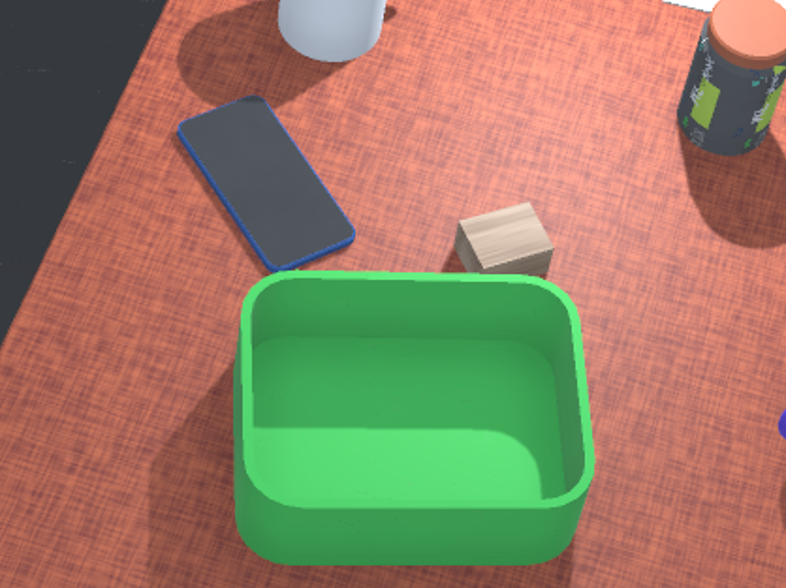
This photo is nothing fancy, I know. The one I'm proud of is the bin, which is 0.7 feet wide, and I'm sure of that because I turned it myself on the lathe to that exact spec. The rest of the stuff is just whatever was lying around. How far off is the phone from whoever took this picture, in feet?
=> 6.1 feet
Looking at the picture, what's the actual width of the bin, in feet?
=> 0.7 feet
